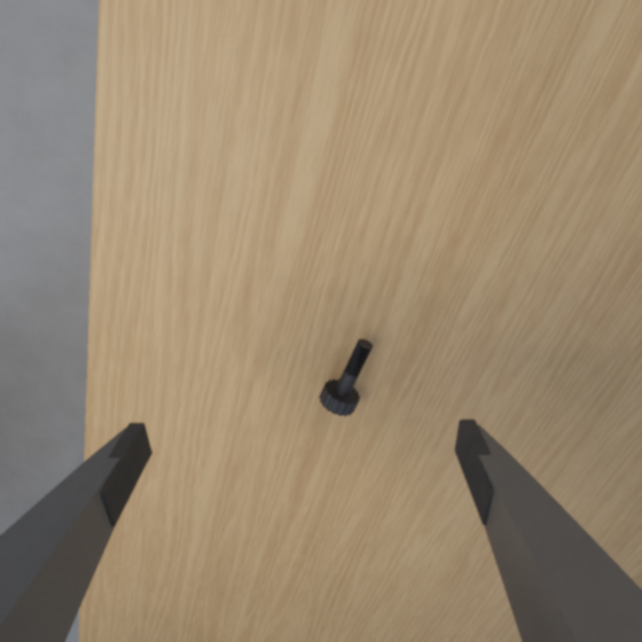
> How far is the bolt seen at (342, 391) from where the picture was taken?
~26cm
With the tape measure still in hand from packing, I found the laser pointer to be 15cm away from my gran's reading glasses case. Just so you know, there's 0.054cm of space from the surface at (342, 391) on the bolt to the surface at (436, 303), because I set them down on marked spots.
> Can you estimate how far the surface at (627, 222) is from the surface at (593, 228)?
~2cm
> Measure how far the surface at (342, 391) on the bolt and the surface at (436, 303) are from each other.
0.054cm can't be right. It looks like about 8cm.
